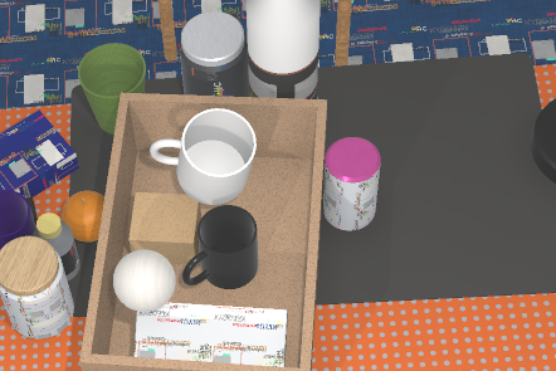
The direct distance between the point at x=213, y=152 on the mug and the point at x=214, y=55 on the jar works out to 0.12 m.
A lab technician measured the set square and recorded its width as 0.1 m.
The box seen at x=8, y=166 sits 1.8 m from the camera.
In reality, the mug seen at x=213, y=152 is 0.11 m wide.
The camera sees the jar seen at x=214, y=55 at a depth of 1.72 m.
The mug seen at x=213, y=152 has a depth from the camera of 1.73 m.
